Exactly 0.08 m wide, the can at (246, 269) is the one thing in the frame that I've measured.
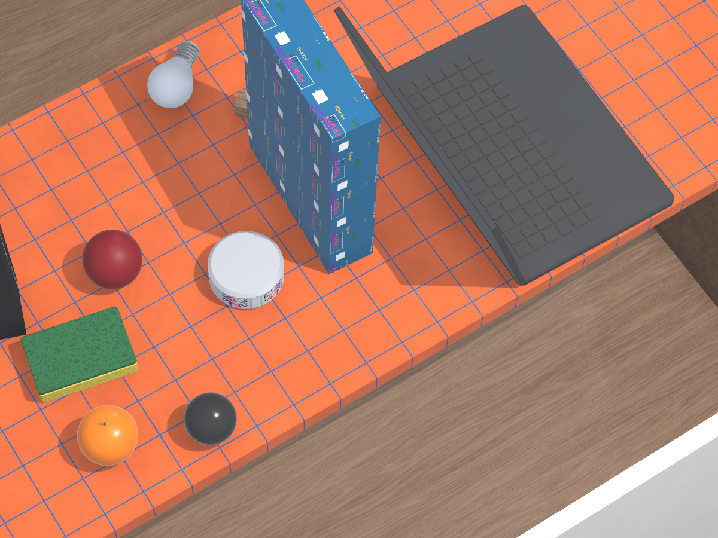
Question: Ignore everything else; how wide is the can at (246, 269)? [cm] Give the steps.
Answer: Physical size ≈ 8.0 cm (your figure)
So the width is 8.0 cm.
